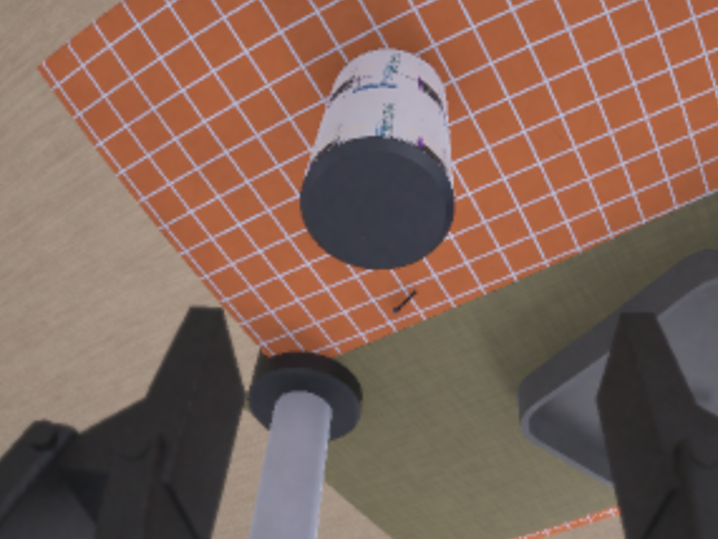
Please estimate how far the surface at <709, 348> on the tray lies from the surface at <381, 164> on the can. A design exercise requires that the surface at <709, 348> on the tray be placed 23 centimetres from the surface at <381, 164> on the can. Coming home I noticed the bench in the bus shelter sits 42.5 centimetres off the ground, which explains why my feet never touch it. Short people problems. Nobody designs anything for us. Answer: Approx. 35.1 centimetres
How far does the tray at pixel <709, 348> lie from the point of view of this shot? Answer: Approx. 46.7 centimetres
